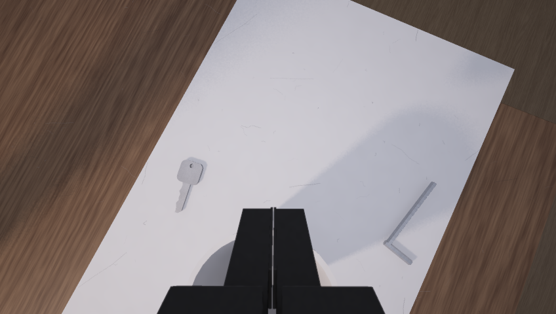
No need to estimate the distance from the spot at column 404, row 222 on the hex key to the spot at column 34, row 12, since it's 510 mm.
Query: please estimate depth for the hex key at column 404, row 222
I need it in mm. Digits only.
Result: 228
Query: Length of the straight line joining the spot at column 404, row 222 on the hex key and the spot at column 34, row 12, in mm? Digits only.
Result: 510
